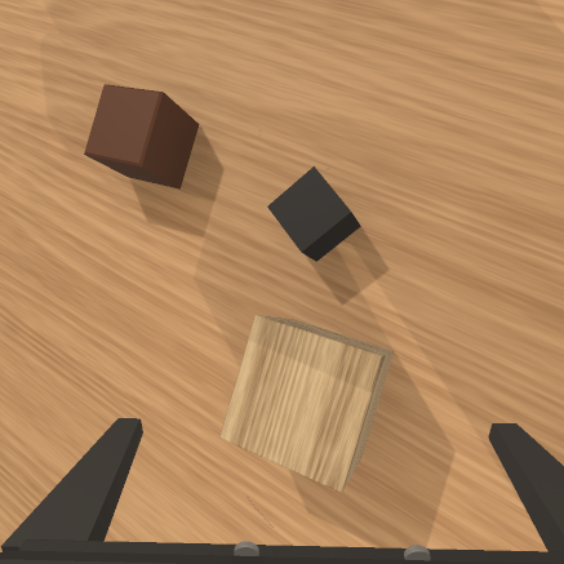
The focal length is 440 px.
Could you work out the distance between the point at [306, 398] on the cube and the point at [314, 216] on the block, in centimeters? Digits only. 7.4
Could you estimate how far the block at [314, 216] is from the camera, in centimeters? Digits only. 18.3
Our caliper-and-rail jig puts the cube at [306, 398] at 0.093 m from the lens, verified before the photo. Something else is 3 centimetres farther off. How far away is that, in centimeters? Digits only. 12.3
